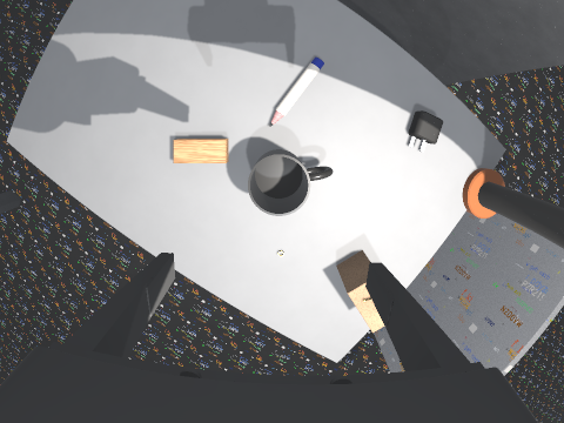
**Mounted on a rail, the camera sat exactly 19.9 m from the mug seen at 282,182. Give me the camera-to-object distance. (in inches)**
19.9 m can't be right. It looks like about 19.9 inches.

